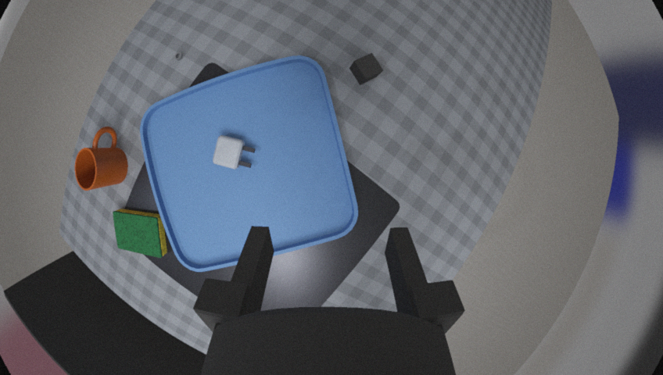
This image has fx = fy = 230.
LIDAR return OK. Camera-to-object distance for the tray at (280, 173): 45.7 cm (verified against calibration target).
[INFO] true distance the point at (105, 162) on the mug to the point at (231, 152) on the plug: 29.8 cm.
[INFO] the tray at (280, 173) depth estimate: 45.7 cm.
